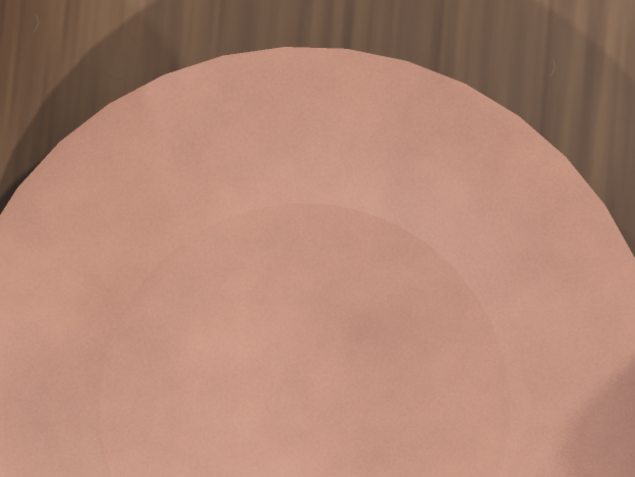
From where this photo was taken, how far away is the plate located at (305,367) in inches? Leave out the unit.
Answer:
40
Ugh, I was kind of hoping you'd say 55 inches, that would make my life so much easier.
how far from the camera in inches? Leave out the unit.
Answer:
40
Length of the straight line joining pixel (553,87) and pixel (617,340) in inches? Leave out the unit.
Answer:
4
